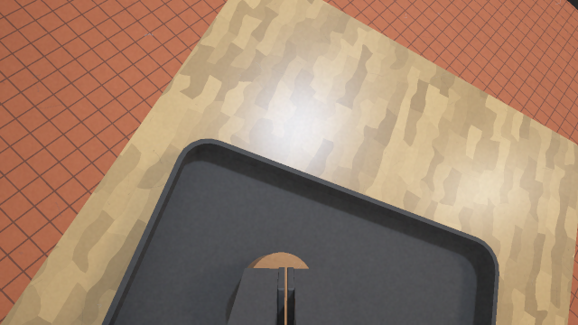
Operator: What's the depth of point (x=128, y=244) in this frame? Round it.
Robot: The camera is separated from point (x=128, y=244) by 0.18 m.
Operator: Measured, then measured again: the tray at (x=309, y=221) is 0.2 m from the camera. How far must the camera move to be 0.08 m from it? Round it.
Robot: It works out to 0.12 m.
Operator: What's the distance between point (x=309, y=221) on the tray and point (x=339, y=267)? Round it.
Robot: The segment joining point (x=309, y=221) on the tray and point (x=339, y=267) has a length of 0.03 m.
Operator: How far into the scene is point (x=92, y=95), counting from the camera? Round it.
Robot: Point (x=92, y=95) has a depth from the camera of 0.2 m.
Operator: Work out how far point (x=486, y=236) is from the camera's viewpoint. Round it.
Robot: The camera sees point (x=486, y=236) at a depth of 0.23 m.
